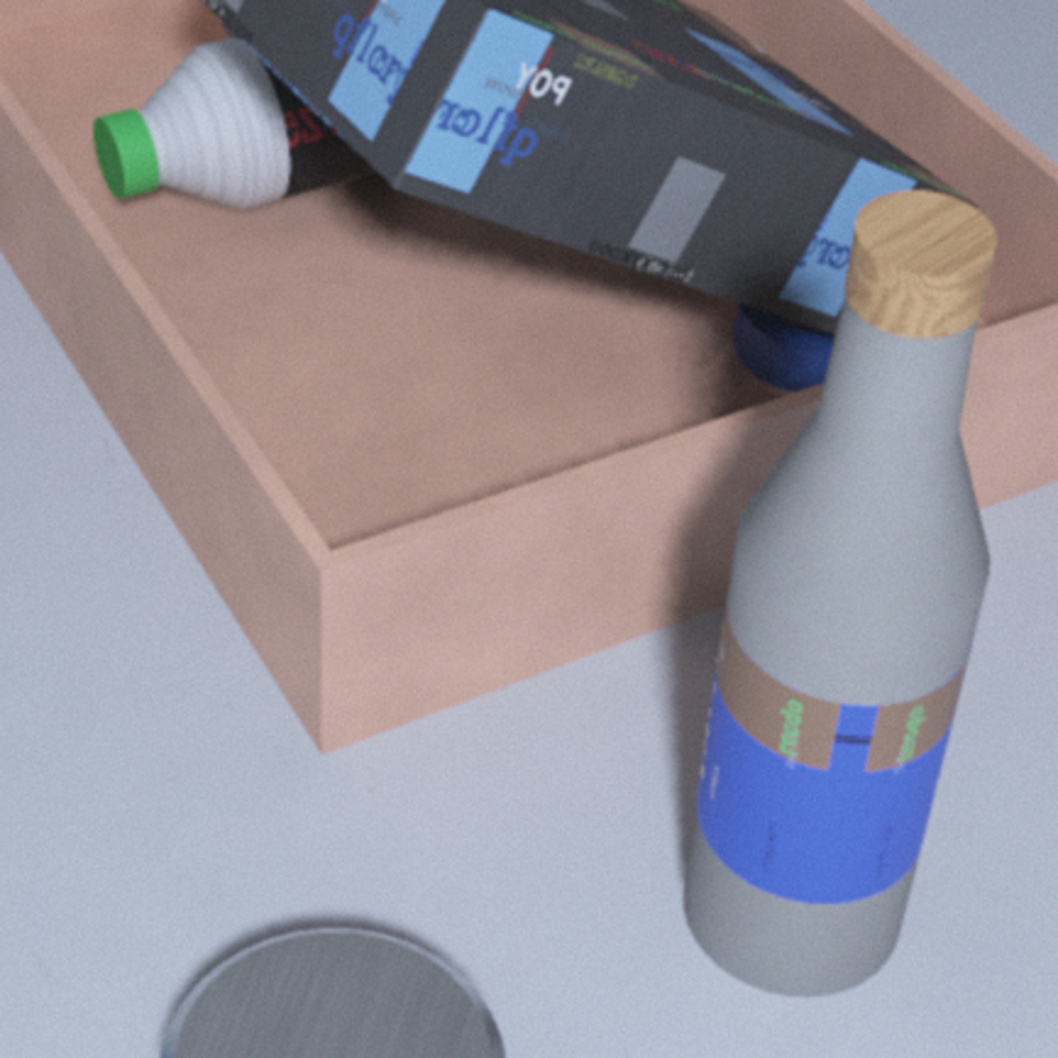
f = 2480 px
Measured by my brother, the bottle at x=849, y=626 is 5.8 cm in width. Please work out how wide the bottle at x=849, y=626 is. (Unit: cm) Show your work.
Real span ≈ 5.8 cm (your figure)
There's nothing to calculate: the width is 5.8 cm.
